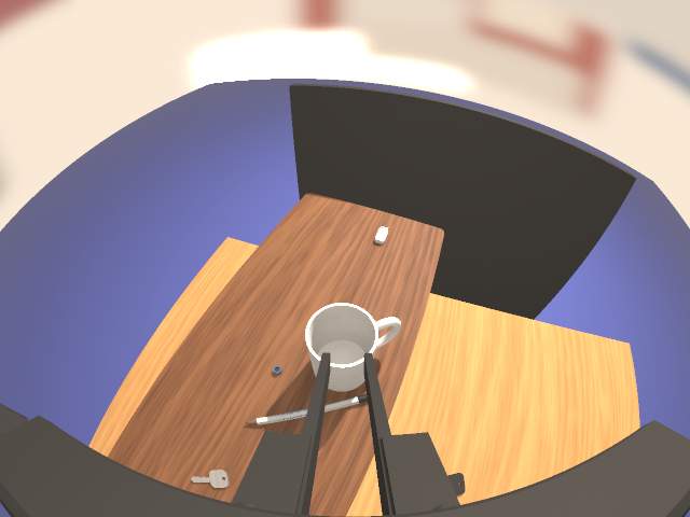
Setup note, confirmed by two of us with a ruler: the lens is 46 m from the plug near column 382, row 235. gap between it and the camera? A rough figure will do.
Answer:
It looks closer to 46 cm, so I'd double-check that 46 m.
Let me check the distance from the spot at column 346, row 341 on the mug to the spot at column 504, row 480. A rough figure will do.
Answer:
~27 cm
